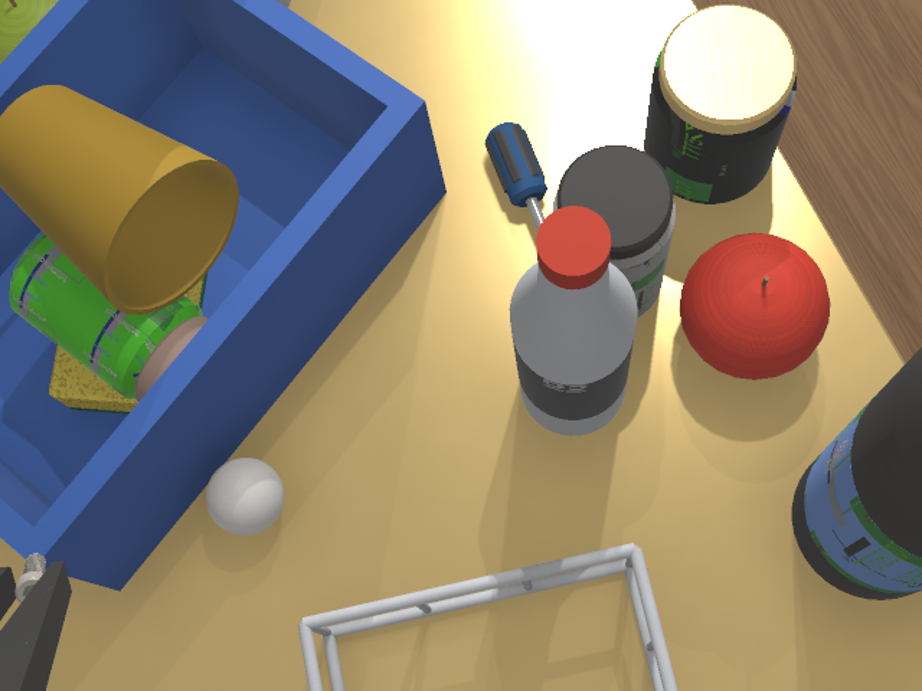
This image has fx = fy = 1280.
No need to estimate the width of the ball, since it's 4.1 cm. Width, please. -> 4.1 cm
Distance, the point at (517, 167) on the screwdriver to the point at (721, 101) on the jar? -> 13.6 cm
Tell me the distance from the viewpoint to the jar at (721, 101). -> 65.8 cm
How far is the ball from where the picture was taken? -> 68.7 cm
